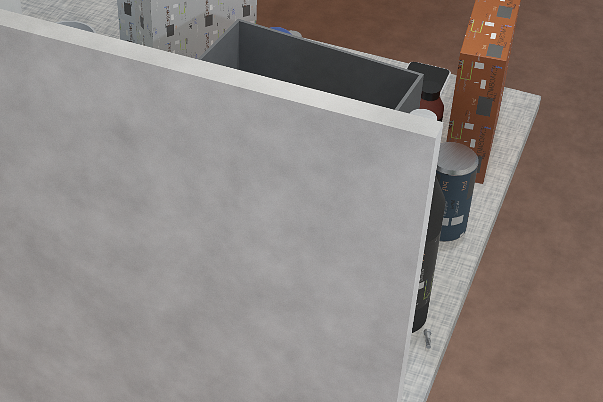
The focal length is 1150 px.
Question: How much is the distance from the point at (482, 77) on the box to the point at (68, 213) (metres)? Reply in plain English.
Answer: My estimate is 0.679 m.

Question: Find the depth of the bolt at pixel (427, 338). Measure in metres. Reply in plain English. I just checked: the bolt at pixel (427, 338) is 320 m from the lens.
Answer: 320 m can't be right. It looks like about 1.374 m.

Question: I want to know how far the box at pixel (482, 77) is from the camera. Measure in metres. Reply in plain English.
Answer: Close to 1.493 m.

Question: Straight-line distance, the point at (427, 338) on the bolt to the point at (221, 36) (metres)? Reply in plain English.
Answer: Estimated: 0.46 m.

